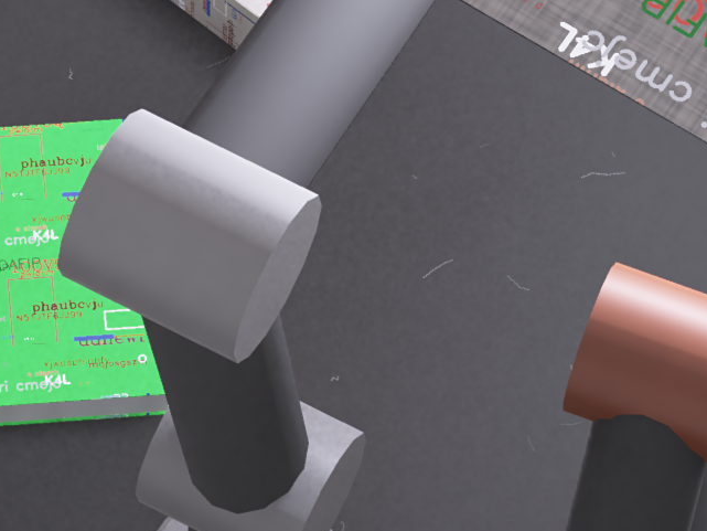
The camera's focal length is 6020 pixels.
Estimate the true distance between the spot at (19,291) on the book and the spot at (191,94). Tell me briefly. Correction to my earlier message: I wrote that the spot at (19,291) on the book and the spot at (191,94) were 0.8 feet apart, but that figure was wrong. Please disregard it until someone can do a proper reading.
Looks like 0.6 feet.
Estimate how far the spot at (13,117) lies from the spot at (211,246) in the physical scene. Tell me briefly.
About 2.8 feet.
